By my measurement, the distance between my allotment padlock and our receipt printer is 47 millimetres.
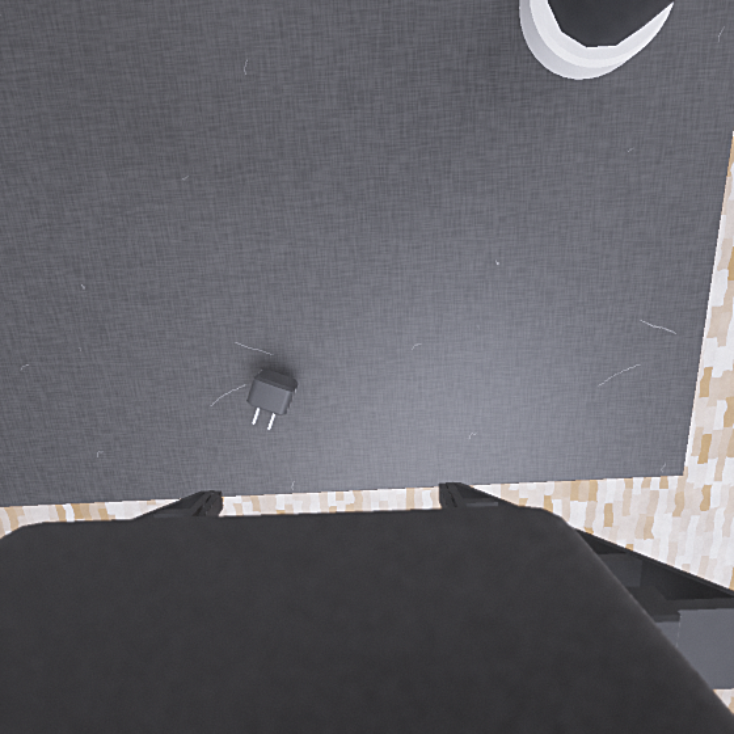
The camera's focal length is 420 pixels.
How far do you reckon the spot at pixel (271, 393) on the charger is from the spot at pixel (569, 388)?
235 millimetres
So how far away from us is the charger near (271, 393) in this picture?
312 millimetres
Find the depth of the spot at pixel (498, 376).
336 millimetres
